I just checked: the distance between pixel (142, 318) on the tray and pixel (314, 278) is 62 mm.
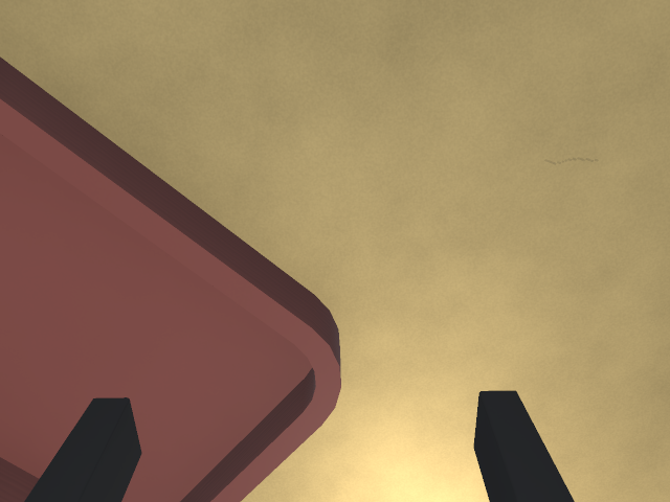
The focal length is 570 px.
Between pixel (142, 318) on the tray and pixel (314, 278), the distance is 62 mm.
